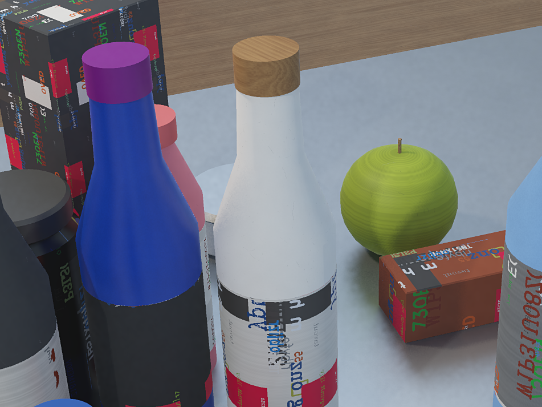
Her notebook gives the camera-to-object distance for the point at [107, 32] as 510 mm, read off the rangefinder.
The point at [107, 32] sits 510 mm from the camera.
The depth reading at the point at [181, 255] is 444 mm.
